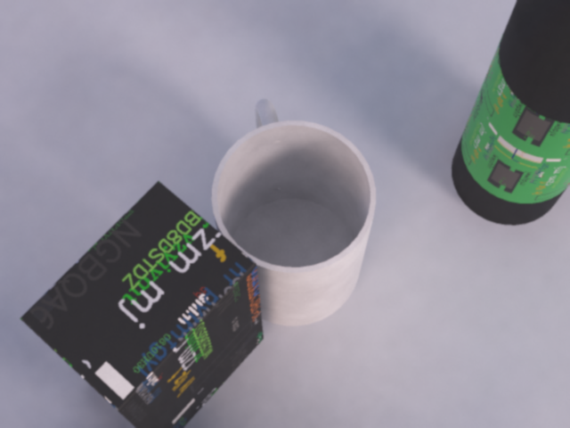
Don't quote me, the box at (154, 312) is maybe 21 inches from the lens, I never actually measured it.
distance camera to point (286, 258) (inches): 23.7
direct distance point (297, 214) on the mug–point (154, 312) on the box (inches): 7.9
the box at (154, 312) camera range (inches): 17
